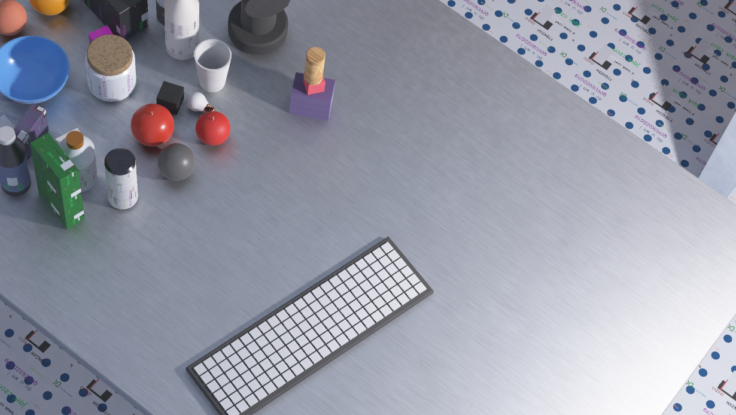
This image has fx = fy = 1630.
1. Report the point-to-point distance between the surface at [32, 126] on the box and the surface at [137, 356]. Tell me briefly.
That's roughly 0.45 metres.
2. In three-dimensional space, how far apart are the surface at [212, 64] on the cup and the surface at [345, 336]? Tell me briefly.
It comes to 0.59 metres.
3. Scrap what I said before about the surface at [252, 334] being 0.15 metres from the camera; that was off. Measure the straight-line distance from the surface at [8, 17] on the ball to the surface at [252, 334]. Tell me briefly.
Estimated: 0.75 metres.
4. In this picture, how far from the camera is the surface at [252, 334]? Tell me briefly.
It's 2.78 metres away.
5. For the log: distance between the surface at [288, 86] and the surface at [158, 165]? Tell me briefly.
About 0.31 metres apart.
